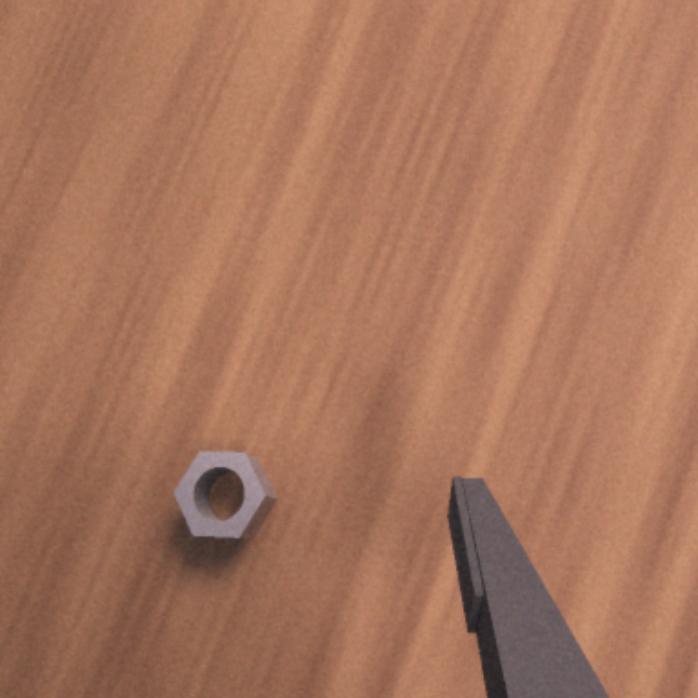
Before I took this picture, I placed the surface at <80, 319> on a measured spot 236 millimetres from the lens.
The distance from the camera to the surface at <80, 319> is 236 millimetres.
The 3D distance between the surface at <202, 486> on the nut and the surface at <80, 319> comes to 59 millimetres.
